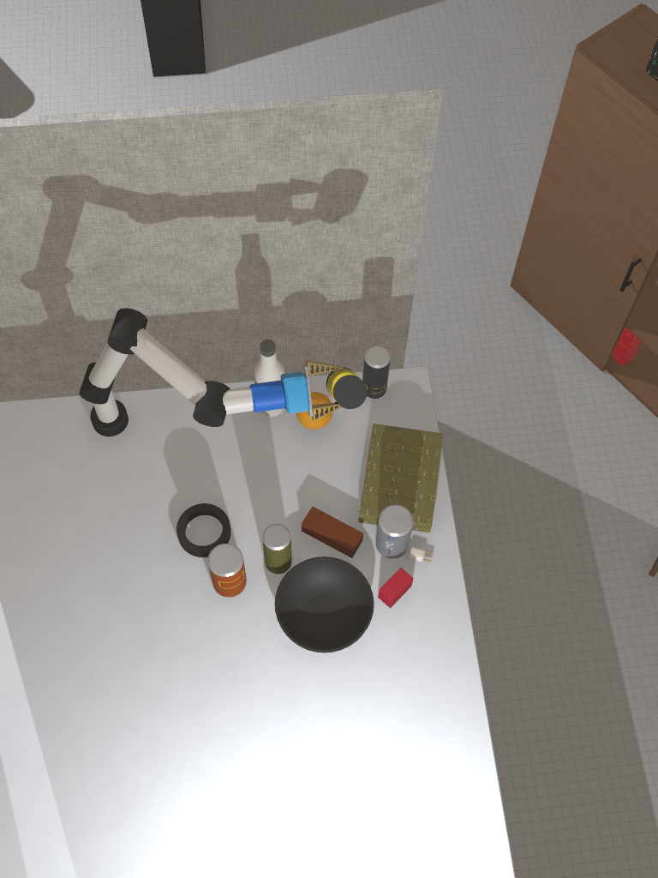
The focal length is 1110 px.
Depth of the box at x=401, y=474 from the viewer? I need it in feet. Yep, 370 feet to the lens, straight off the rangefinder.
It looks closer to 7 feet, so I'd double-check that 370 feet.

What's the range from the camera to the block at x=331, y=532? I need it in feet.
about 7 feet

